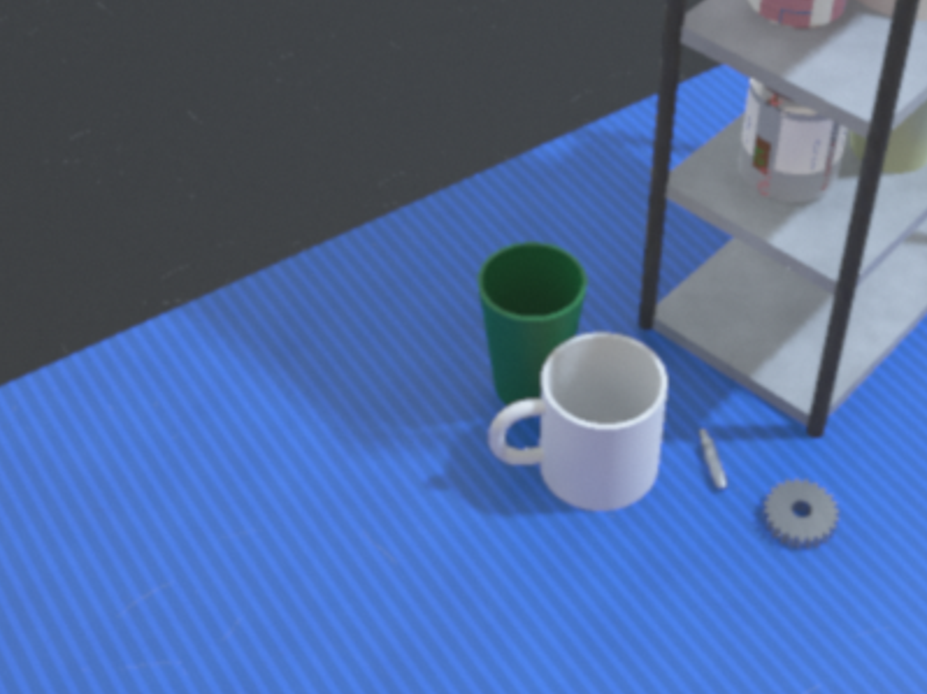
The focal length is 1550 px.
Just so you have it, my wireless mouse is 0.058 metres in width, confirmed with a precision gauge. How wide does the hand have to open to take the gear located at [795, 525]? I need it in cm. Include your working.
Distance ≈ 102.6 cm
Edges: (766, 506), (838, 524)
Apparent size = sqrt((838 - 766)^2 + (524 - 506)^2) = 74 px
True size = distance * apparent size / focal length = 102.6 * 74 / 1550 = 4.9 cm
